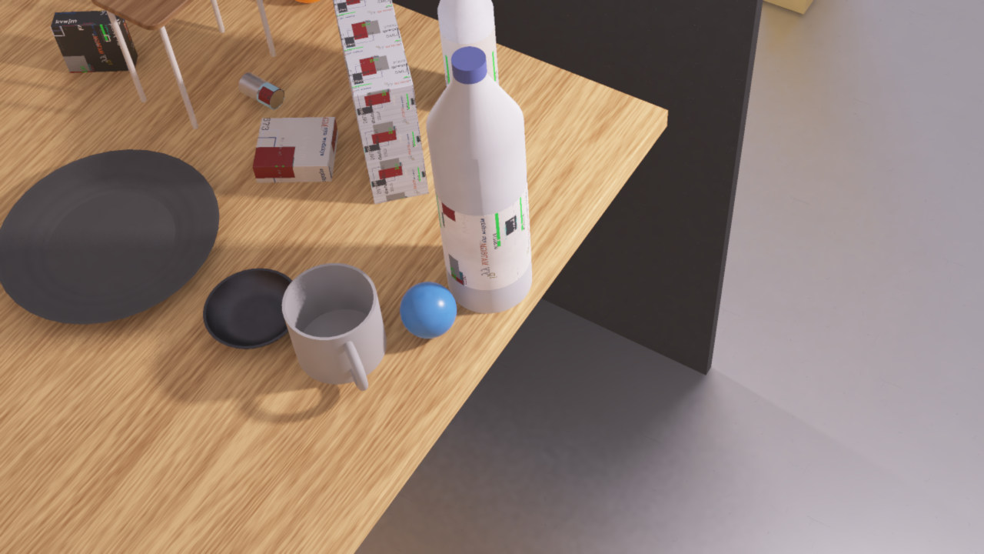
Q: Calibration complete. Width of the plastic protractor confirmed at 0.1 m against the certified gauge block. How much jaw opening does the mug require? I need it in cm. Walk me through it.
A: Distance from the camera ≈ 123.9 cm
Endpoints: (291, 338), (381, 319)
Size in the image = √((381 − 291)² + (338 − 319)²) = 92 px
Focal length ≈ 1290 px
Real size = distance from the camera × size in the image ÷ focal length = 123.9 × 92 ÷ 1290 = 8.8 cm
